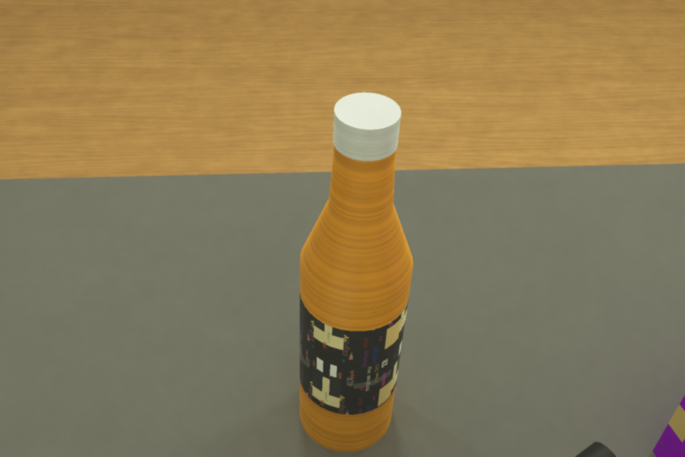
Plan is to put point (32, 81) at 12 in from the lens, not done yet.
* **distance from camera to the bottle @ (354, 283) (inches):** 14.7
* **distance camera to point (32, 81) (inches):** 75
